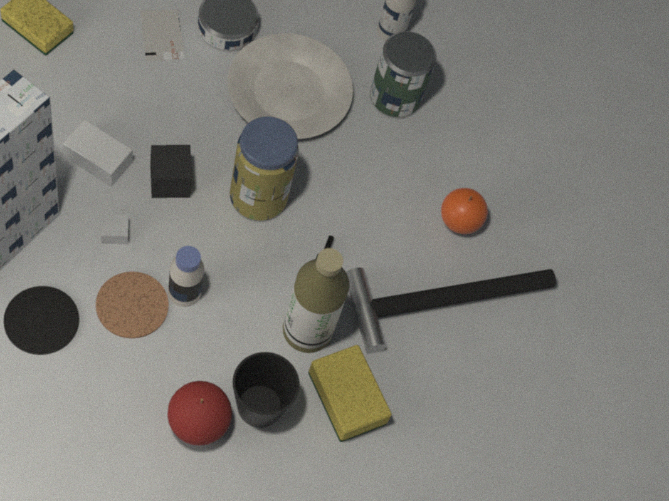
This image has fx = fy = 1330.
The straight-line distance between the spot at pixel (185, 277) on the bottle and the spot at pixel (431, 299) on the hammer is 0.32 metres.
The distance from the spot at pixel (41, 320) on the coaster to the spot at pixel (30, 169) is 0.2 metres.
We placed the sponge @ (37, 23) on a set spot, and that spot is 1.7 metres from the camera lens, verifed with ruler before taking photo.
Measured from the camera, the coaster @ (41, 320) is 1.54 metres away.
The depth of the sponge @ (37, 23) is 1.7 metres.
